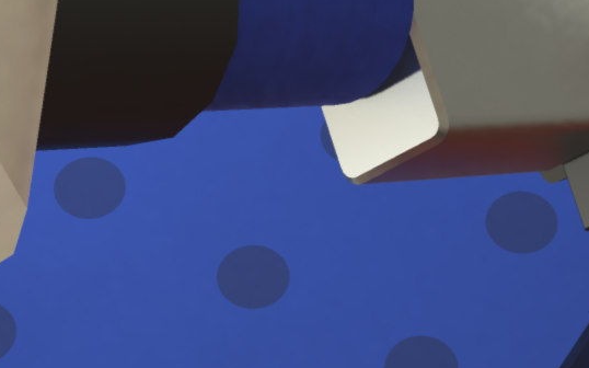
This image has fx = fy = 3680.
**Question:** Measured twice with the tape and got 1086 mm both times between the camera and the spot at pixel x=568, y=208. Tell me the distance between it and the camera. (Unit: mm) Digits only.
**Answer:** 1086

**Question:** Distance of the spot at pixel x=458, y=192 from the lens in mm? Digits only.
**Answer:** 1089

